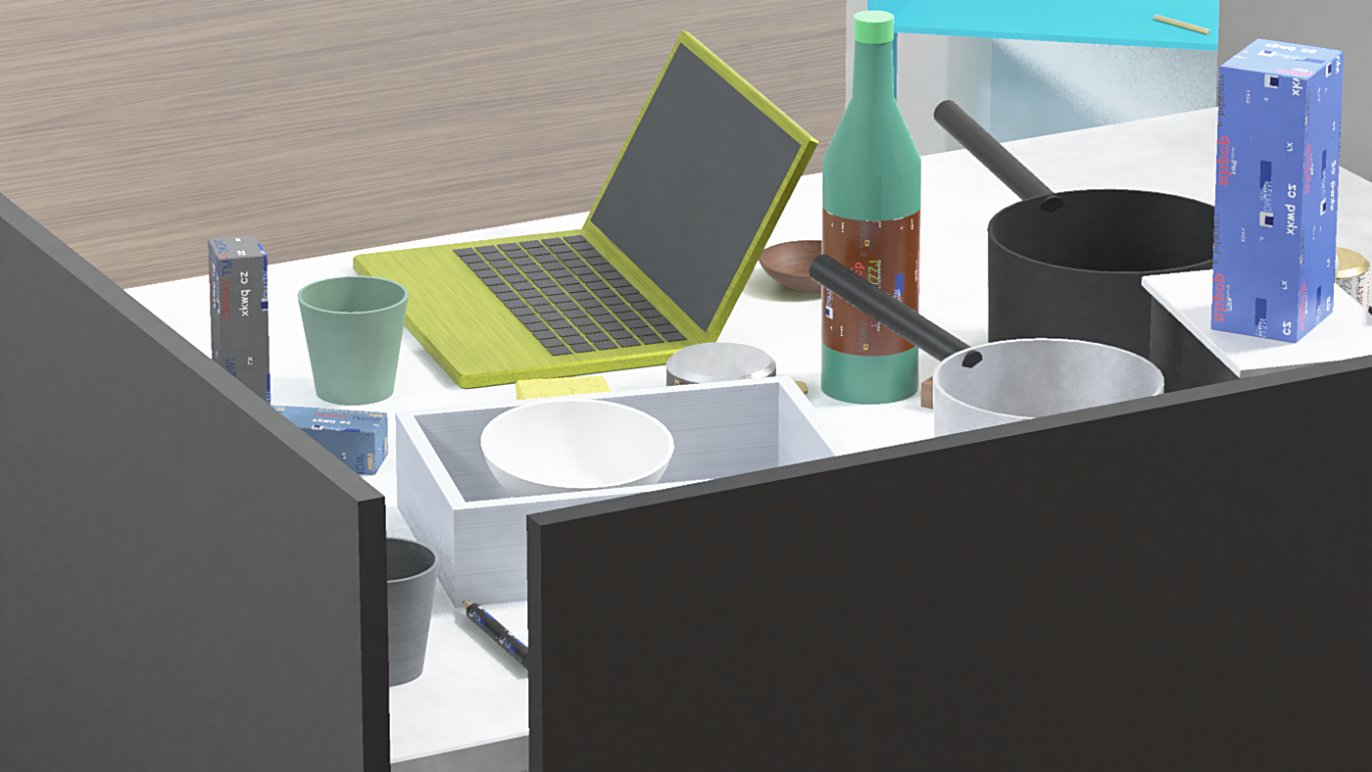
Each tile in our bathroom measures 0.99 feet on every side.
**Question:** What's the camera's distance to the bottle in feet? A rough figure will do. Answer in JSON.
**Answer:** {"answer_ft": 15}

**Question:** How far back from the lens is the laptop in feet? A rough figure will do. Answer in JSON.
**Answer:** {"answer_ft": 16}

